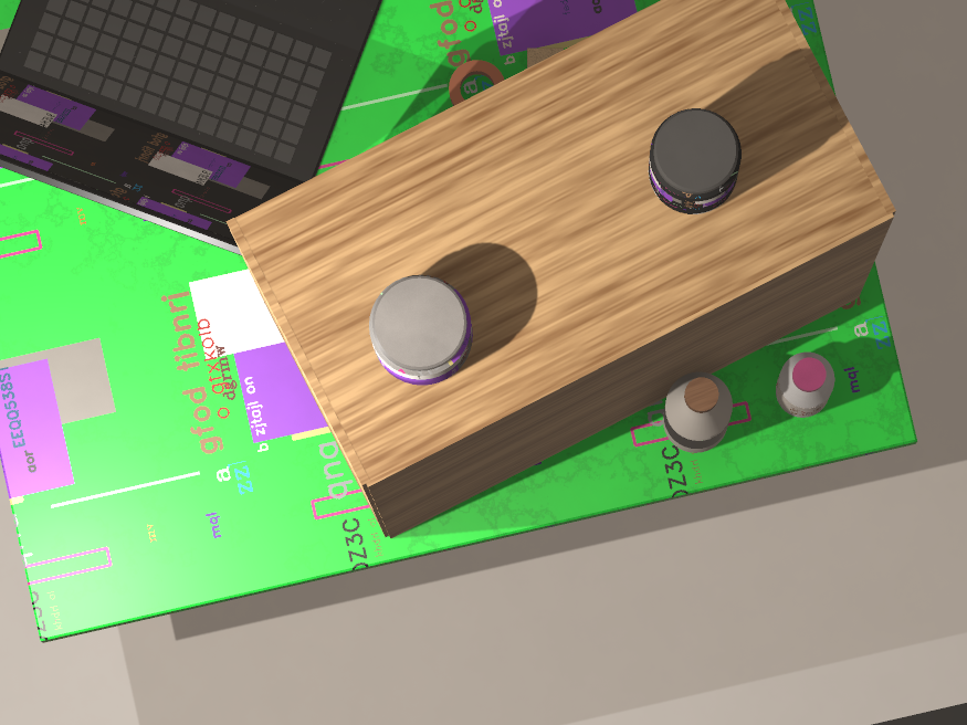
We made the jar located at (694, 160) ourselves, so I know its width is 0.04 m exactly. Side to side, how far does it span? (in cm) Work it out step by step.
True size ~ 4.0 cm (given)
There's nothing to calculate: the width is 4.0 cm.
